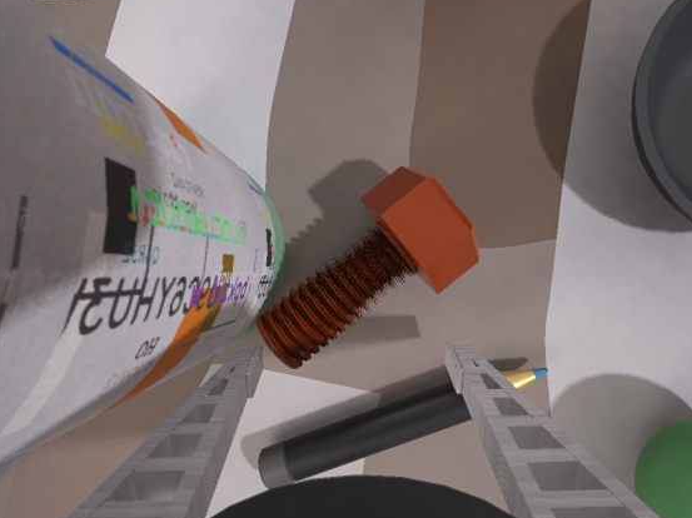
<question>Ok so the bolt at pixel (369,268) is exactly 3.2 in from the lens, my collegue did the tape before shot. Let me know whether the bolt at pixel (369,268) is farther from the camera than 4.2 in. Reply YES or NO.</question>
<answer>NO.</answer>
